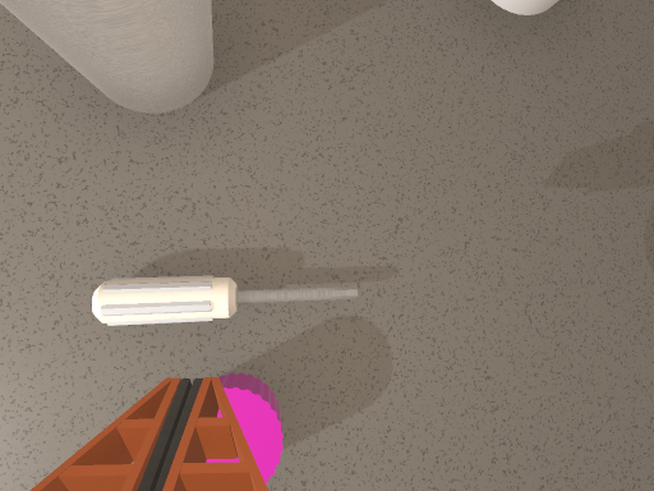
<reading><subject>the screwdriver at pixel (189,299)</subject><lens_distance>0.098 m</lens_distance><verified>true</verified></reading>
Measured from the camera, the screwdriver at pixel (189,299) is 0.098 m away.
